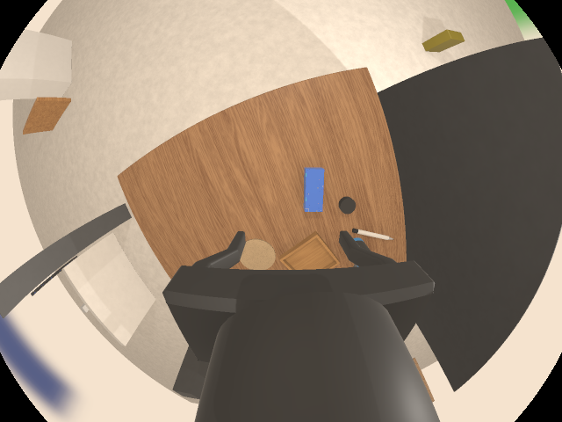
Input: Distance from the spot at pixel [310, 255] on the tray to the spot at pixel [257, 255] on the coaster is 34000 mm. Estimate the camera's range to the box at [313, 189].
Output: It's about 409 mm away.
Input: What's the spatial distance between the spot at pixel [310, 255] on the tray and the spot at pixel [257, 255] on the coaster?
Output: Roughly 136 mm. The 34000 mm figure must have the wrong number or unit.
